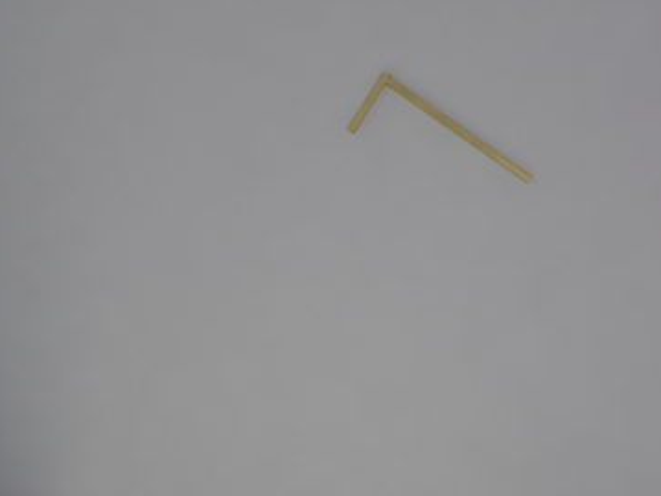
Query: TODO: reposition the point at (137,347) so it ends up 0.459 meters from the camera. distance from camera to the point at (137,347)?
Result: 0.333 meters.
